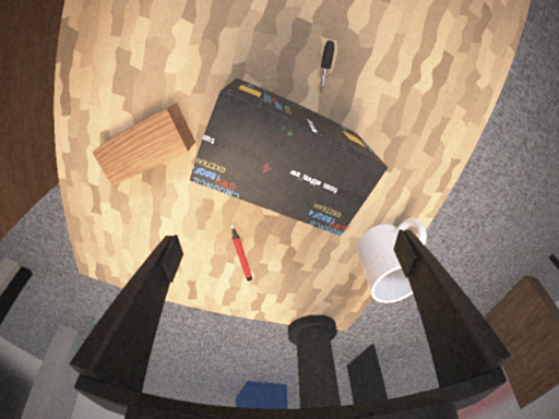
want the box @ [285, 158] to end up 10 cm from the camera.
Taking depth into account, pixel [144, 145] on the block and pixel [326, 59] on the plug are 18.9 cm apart.
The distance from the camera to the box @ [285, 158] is 18.5 cm.
